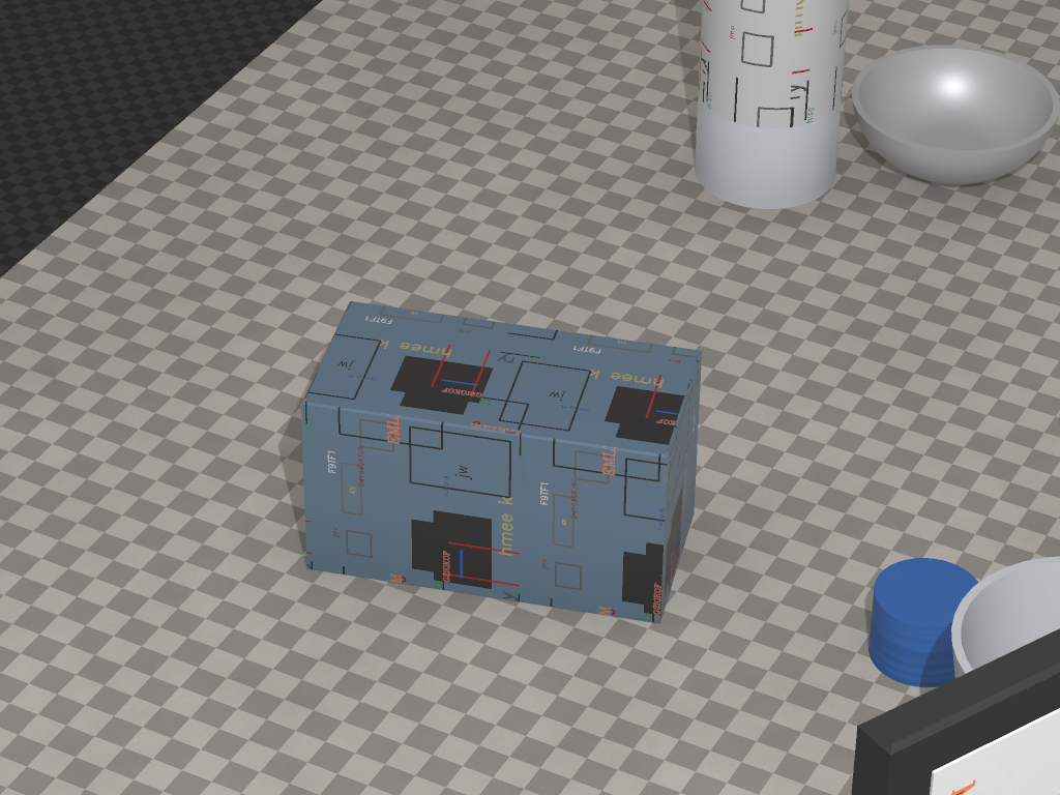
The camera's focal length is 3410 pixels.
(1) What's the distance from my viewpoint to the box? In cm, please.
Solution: 118.3 cm
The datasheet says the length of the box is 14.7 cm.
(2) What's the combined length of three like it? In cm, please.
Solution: 44.1 cm
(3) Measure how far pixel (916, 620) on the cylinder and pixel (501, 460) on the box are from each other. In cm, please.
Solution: 15.4 cm
